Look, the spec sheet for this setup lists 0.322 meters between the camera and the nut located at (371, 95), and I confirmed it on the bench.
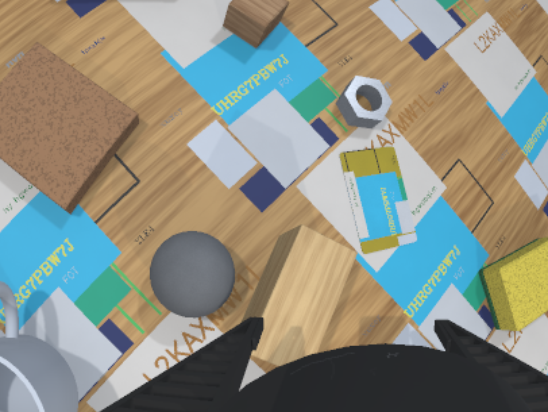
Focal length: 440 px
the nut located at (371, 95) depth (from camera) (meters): 0.322
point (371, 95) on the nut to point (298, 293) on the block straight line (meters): 0.171
